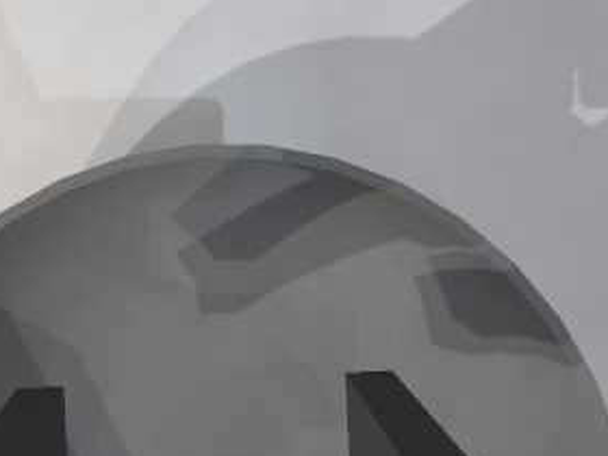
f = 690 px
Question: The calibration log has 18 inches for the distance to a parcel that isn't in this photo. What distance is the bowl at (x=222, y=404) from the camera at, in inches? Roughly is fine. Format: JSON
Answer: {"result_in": 8}

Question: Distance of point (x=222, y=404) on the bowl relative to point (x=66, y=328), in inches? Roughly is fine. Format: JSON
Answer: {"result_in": 2}

